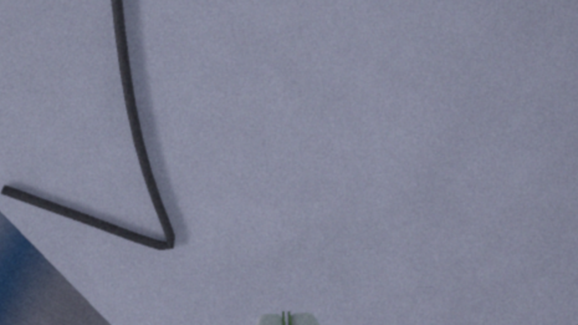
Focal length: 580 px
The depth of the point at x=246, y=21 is 12 inches.
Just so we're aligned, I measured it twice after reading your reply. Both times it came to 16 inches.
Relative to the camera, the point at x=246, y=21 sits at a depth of 16 inches.
